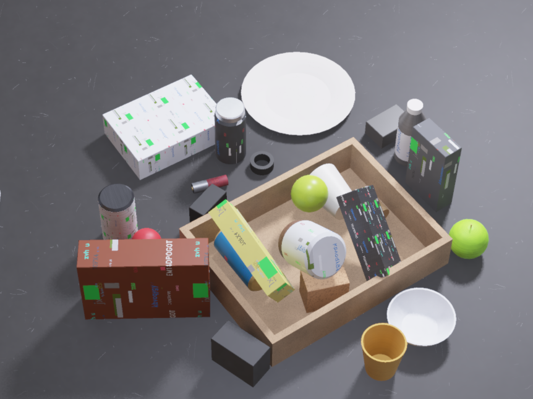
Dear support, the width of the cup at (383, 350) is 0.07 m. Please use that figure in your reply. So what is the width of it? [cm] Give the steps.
Real size = 7.0 cm (your figure)
There's nothing to calculate: the width is 7.0 cm.
